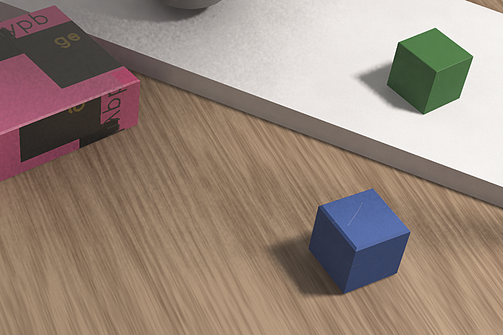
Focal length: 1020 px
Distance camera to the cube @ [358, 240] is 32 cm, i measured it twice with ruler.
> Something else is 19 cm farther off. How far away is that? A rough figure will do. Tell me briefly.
That comes to 51 cm.
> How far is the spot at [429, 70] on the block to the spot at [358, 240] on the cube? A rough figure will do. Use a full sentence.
A straight line from the spot at [429, 70] on the block to the spot at [358, 240] on the cube would be 9 cm long.
